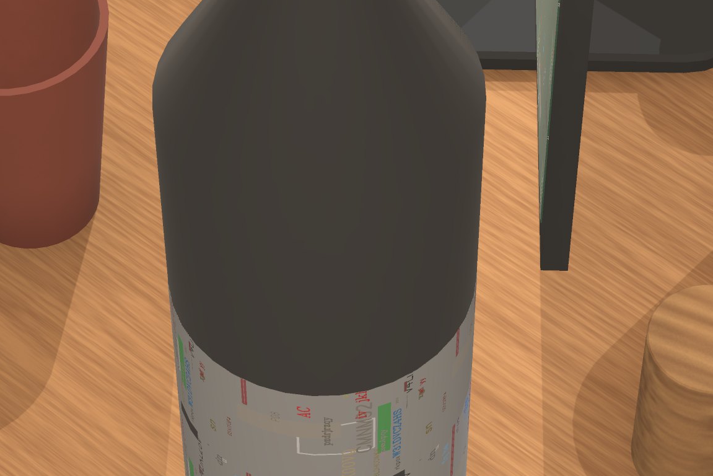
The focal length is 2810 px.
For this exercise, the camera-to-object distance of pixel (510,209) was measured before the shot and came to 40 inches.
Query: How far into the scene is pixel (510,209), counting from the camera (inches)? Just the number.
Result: 40
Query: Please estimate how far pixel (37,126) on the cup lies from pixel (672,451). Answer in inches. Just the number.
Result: 9
